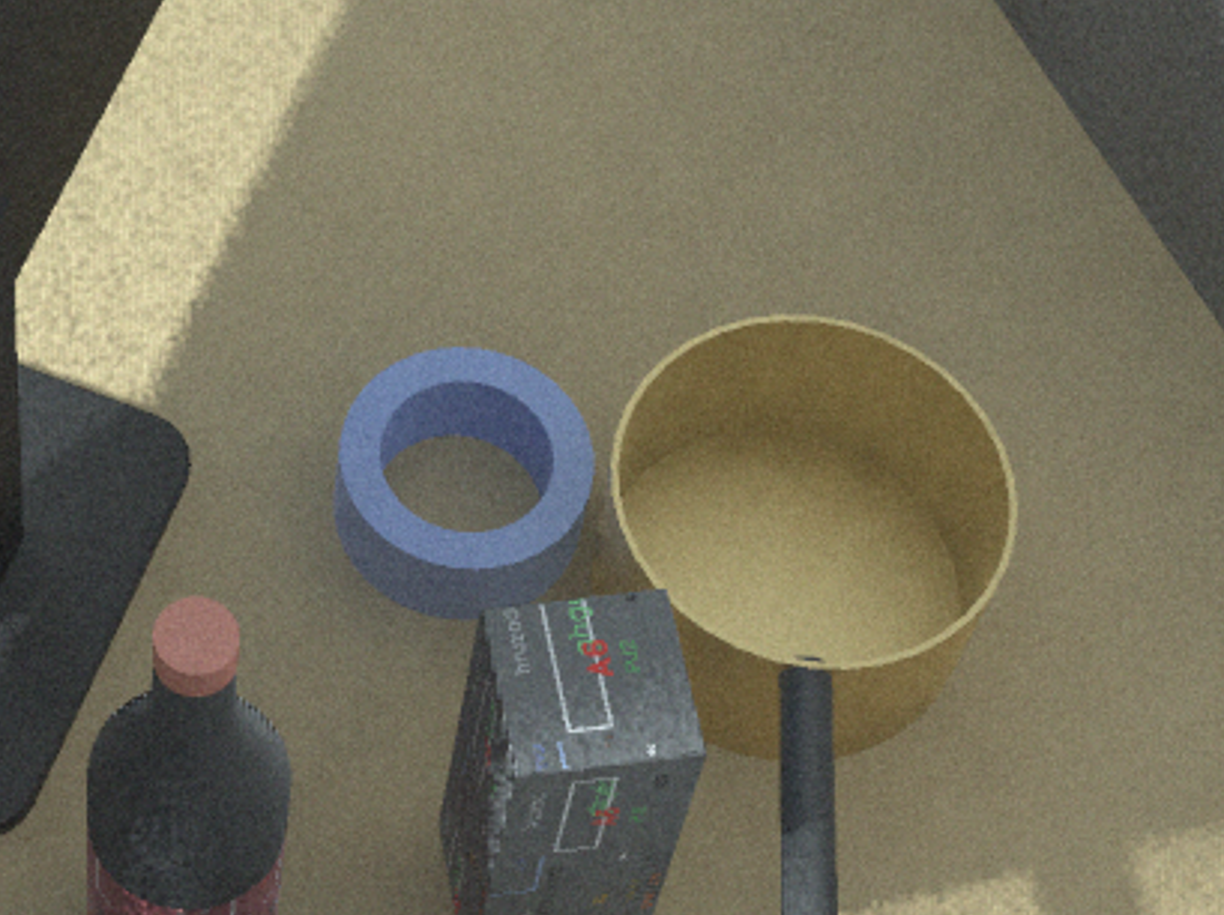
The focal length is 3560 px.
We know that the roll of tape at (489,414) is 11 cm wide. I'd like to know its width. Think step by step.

Actual size ~ 11.0 cm (from the question)
Answer: 11.0 cm
